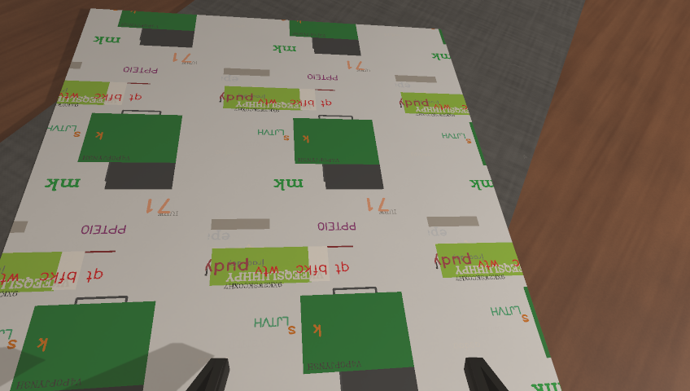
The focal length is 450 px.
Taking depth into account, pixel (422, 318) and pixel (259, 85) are 146 mm apart.
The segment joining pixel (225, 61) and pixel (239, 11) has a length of 46 mm.
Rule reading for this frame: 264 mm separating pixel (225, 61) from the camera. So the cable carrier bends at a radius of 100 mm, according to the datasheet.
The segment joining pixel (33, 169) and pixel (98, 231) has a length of 47 mm.
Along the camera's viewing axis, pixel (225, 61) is 264 mm out.
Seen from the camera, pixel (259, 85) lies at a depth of 256 mm.
